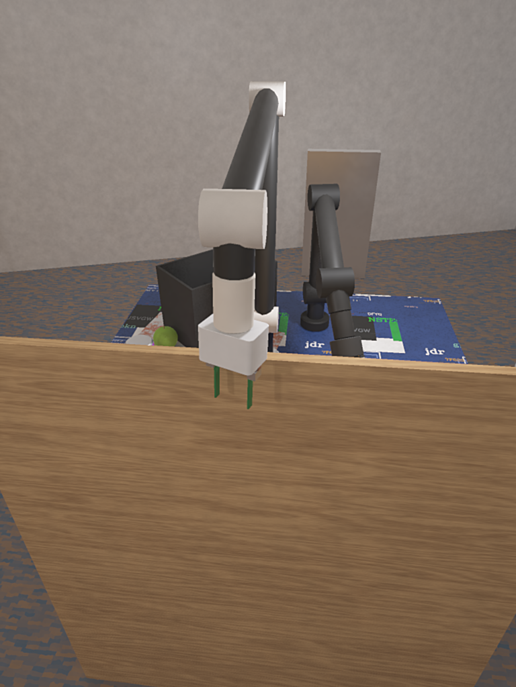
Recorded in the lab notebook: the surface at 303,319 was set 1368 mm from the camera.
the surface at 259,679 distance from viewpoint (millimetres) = 1208
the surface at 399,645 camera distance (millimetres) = 1035
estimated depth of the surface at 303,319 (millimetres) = 1368
